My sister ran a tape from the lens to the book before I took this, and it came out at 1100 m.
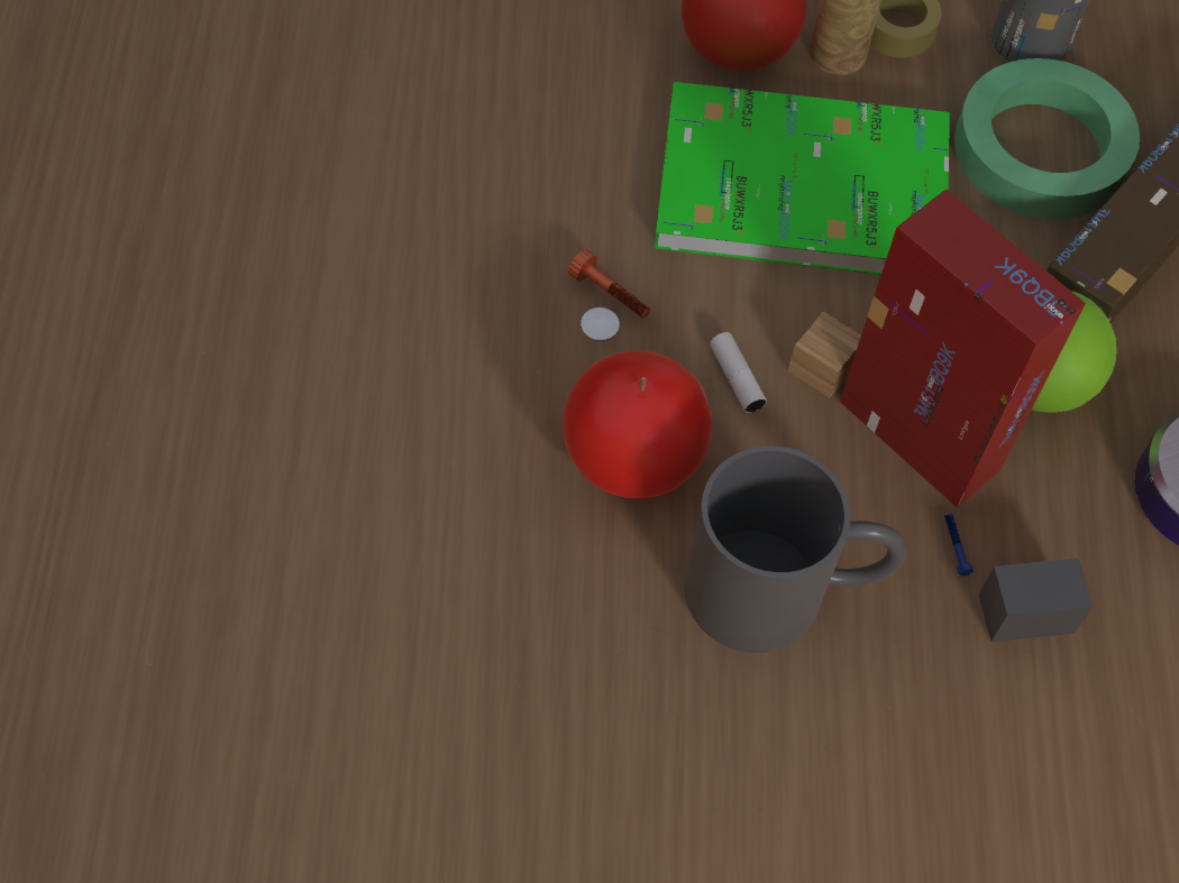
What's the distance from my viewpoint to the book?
That 1100 m doesn't fit this picture. I'd estimate 1122 mm.
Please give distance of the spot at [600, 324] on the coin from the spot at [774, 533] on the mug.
171 mm
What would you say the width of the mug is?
112 mm
